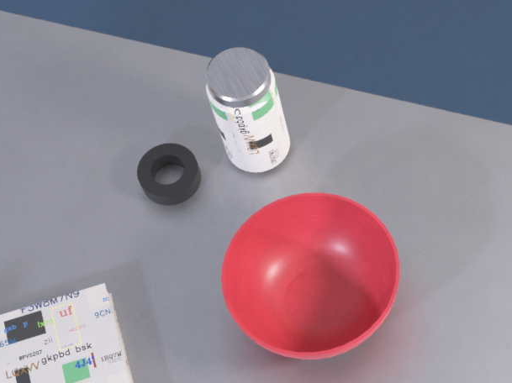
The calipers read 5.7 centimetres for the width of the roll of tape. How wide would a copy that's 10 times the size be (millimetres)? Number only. 570
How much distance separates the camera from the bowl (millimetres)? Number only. 1228
